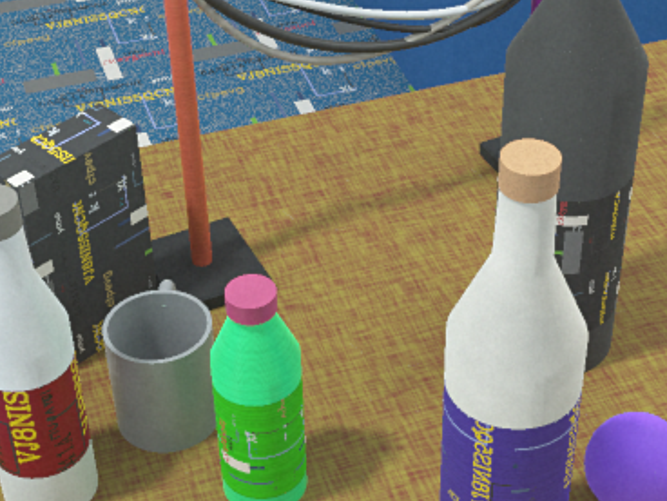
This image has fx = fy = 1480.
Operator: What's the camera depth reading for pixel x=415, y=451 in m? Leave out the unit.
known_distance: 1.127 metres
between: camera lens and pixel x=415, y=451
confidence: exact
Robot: 1.127
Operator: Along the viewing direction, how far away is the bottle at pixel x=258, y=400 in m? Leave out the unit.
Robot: 1.008
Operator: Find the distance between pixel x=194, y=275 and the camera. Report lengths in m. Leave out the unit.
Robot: 1.265
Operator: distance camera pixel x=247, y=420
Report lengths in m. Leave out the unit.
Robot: 1.02
